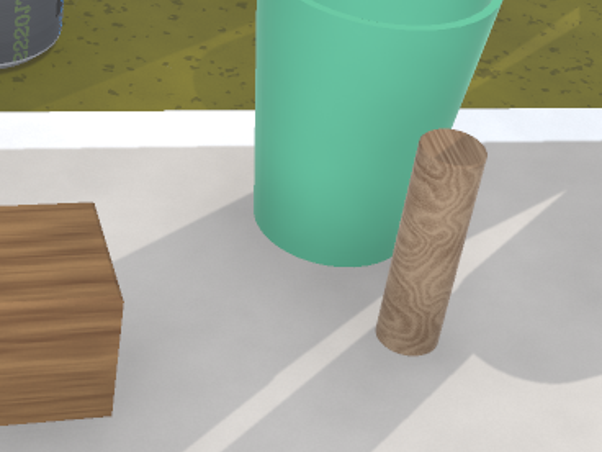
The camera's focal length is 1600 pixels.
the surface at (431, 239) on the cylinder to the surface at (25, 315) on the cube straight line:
127 mm
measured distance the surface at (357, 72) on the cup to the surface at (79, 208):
95 mm
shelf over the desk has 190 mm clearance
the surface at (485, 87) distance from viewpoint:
675 mm
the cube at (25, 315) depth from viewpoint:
441 mm
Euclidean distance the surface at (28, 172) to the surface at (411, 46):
157 mm
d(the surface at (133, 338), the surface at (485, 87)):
234 mm
